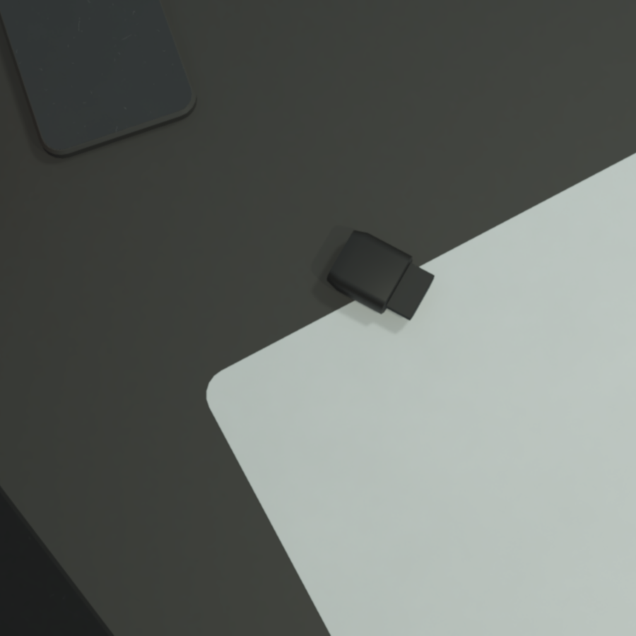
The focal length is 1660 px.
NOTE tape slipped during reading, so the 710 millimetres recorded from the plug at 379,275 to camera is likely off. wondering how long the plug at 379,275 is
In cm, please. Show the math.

Depth ≈ 75.5 cm
Opposite edges: (339, 254), (422, 299)
Apparent size = √((422 - 339)² + (299 - 254)²) = 94 px
Real size = depth · apparent size / focal length = 75.5 · 94 / 1660 = 4.3 cm
